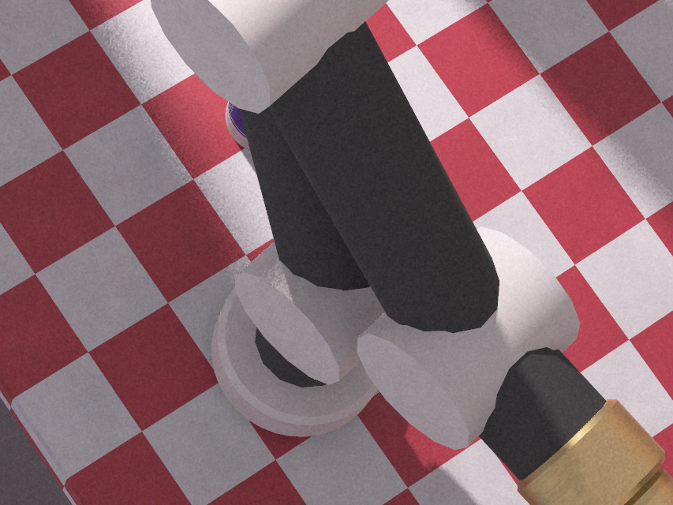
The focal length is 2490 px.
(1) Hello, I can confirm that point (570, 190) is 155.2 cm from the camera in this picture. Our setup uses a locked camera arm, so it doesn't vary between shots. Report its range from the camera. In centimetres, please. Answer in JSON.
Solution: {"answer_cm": 155.2}
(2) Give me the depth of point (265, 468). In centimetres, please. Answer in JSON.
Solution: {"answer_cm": 146.2}
